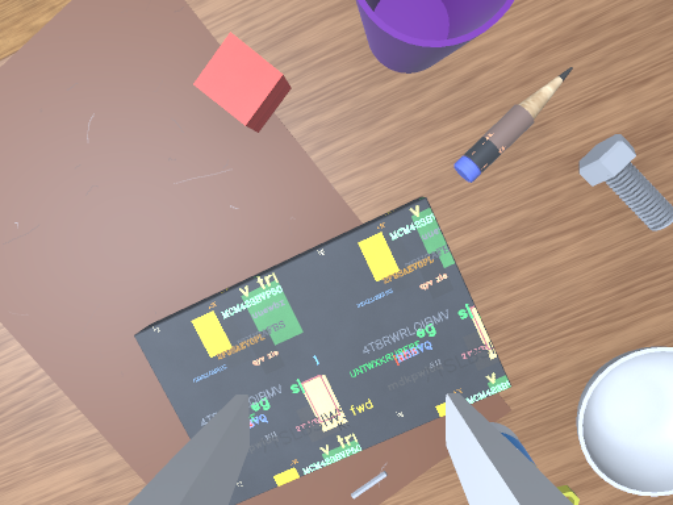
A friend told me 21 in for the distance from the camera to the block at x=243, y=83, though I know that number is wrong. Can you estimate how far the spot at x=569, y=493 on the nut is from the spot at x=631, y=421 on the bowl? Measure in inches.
2.8 in

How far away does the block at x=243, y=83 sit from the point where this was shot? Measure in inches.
11.7 in

